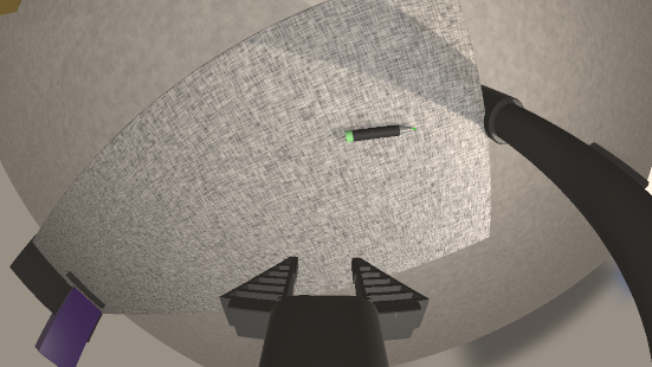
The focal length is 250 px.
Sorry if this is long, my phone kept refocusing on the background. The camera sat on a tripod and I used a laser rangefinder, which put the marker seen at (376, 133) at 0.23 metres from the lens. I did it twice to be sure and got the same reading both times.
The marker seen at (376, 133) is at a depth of 0.23 metres.
